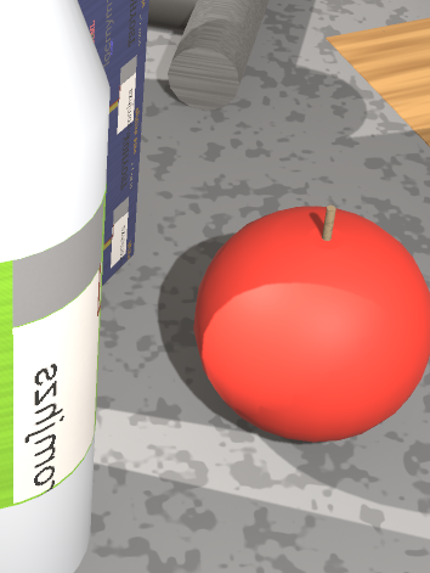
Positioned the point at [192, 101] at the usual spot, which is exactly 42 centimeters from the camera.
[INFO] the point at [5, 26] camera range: 21.2 centimeters
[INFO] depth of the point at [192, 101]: 42 centimeters
